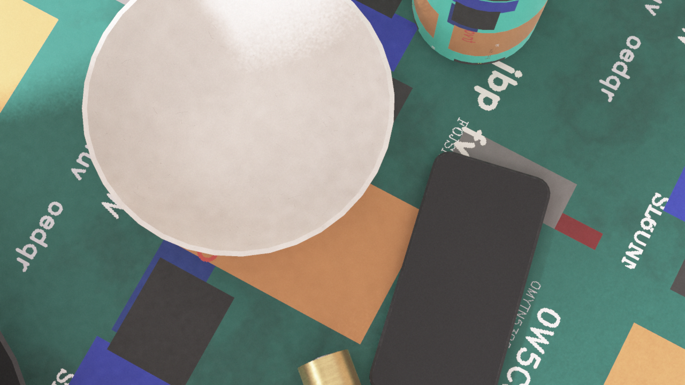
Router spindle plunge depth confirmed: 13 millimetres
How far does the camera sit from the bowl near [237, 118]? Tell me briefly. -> Somewhere near 759 millimetres.
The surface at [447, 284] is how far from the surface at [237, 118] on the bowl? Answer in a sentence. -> It comes to 173 millimetres.
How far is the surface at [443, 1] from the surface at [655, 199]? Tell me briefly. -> About 197 millimetres, straight-line.
